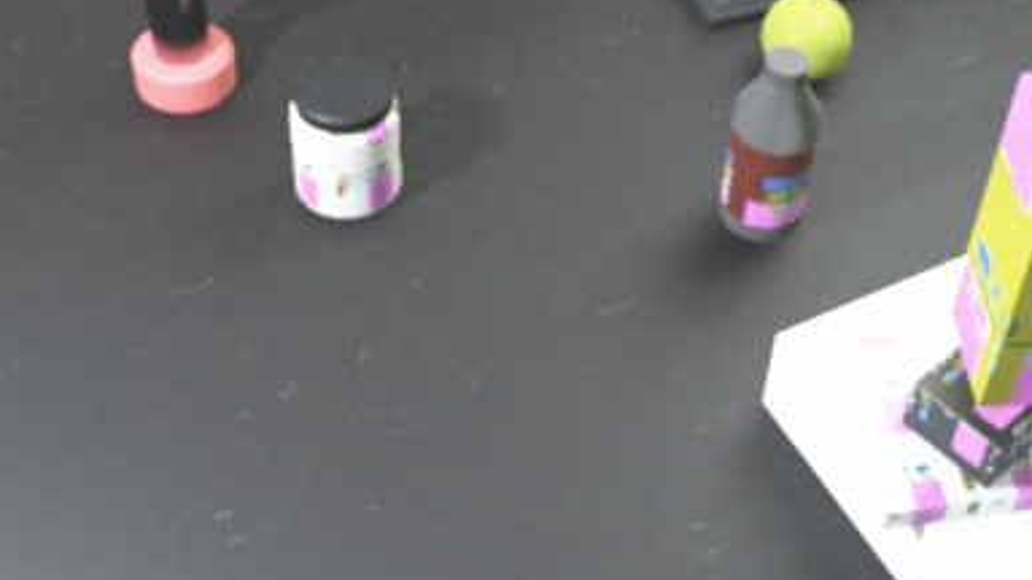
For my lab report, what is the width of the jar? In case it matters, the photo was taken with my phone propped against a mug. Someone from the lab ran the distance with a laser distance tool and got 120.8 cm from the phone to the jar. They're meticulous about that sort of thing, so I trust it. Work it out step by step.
Depth ≈ 120.8 cm, as given
Opposite edges: (295, 137), (397, 137)
Size in the image = 397 − 295 = 102 px
Focal length ≈ 1720 px
Actual size = depth × size in the image / focal length = 120.8 × 102 / 1720 = 7.2 cm
